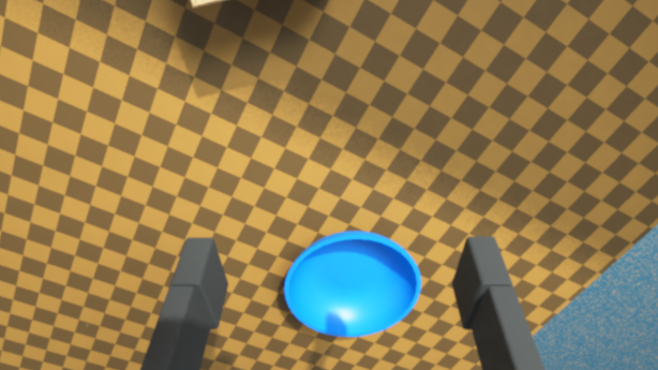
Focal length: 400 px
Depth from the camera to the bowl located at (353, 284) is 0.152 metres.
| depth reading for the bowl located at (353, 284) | 0.152 metres. |
